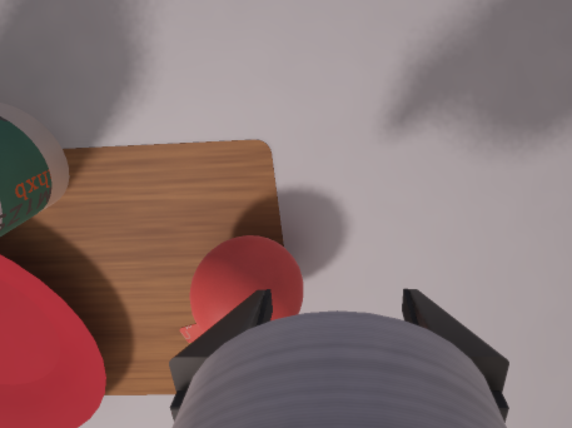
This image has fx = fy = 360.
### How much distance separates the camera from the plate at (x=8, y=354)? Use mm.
326

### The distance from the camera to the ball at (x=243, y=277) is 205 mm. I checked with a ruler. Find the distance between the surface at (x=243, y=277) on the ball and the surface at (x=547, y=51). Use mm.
210

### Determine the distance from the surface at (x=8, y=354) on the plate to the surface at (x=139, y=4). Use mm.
317

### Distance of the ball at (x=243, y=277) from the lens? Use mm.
205

